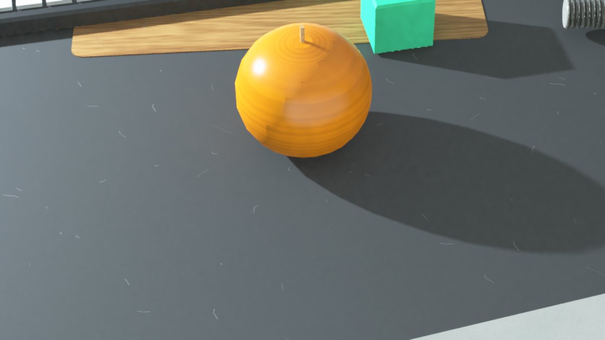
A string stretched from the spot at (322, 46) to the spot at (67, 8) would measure 203 mm.
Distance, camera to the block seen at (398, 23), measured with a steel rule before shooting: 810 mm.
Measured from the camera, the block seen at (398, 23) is 810 mm away.
